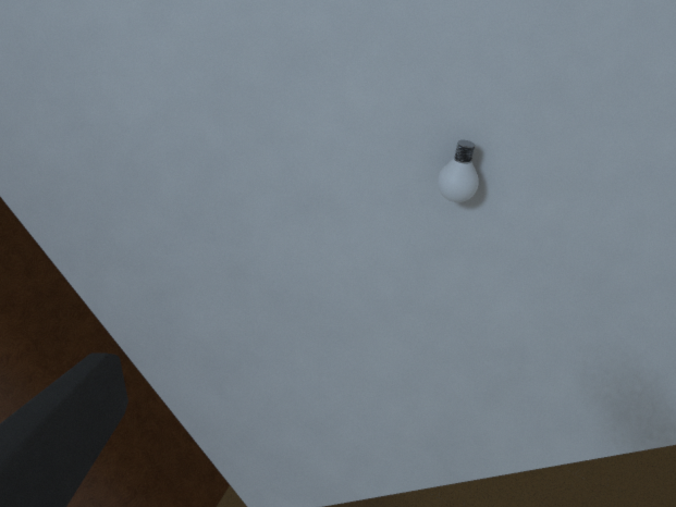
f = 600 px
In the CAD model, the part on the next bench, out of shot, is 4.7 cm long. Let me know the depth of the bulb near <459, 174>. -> Approximately 38.9 cm.
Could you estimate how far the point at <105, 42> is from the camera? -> Roughly 46.3 cm.
